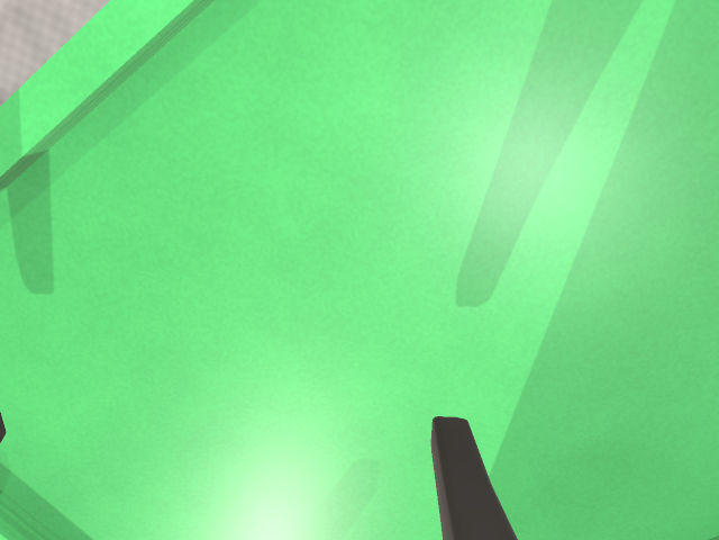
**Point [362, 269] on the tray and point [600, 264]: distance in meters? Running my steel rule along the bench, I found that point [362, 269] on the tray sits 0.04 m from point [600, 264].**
0.04 m

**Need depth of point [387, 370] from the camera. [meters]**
0.098 m

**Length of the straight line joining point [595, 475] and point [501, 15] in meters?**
0.087 m

